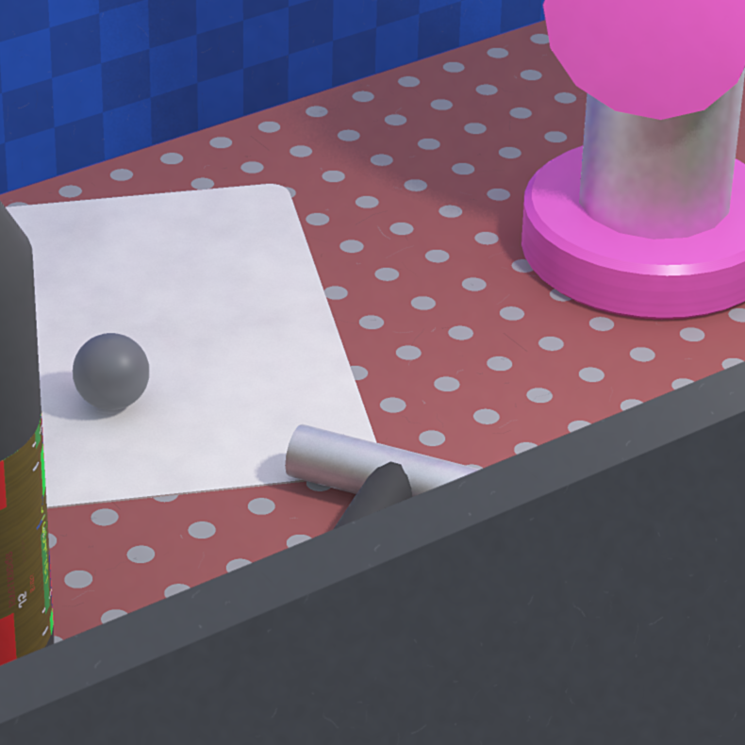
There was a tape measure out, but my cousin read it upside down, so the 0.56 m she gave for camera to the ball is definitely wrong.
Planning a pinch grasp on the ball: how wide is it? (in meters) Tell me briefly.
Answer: The physical width of the ball comes out to 0.04 m.
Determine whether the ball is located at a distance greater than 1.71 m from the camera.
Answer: no
